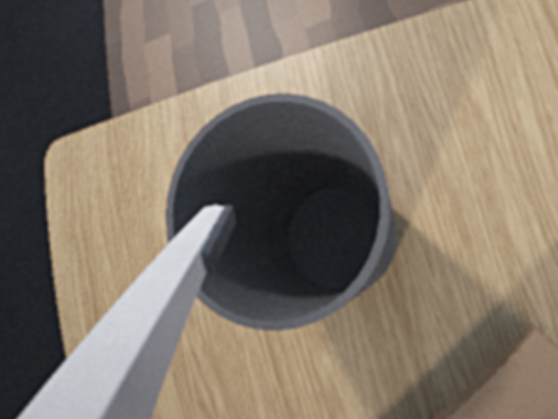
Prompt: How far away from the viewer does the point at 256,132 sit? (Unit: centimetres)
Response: 21.4 cm

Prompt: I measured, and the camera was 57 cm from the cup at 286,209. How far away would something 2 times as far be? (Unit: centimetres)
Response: 114 cm

